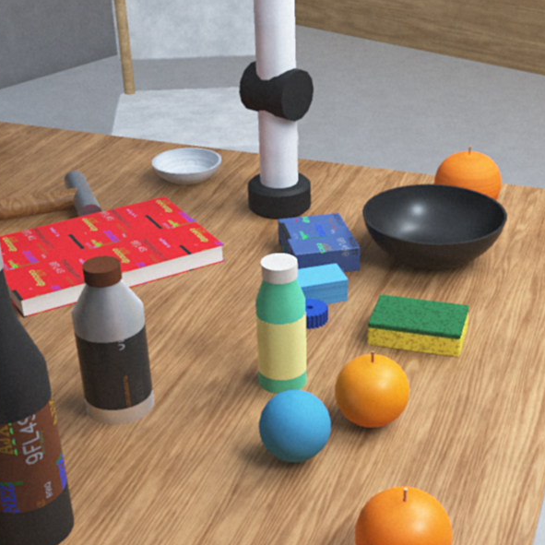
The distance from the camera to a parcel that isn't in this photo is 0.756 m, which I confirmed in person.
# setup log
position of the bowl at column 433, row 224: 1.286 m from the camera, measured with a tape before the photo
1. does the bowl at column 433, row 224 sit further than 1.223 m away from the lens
yes
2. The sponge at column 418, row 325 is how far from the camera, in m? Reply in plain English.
1.04 m from the camera.
